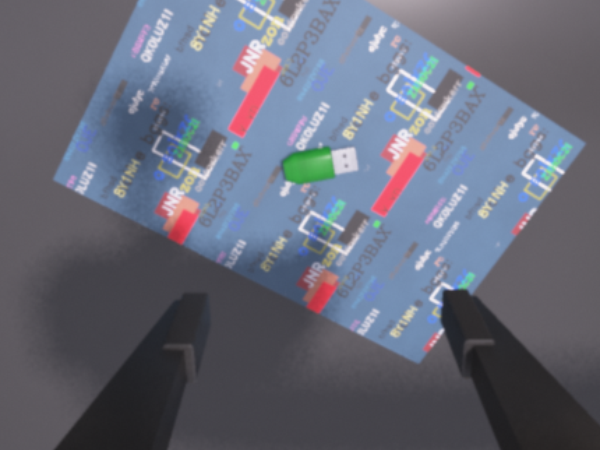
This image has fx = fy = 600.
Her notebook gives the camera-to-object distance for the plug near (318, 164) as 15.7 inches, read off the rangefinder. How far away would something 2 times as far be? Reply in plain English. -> Going by the figure you gave, it's 31.4 inches.
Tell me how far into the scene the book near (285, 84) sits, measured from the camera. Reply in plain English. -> The distance between the lens and the book near (285, 84) is 15.4 inches.
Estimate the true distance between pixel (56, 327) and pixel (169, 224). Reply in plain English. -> The Euclidean distance from pixel (56, 327) to pixel (169, 224) measures 5.5 inches.
